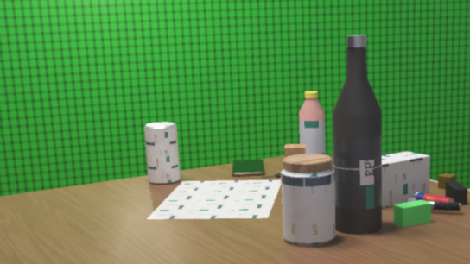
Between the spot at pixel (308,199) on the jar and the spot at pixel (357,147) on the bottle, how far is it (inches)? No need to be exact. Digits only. 5
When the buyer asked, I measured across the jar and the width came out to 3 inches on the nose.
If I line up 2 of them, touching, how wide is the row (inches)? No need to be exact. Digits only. 6
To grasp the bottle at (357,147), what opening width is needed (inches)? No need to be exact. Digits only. 3
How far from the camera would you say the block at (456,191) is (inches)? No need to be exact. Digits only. 52
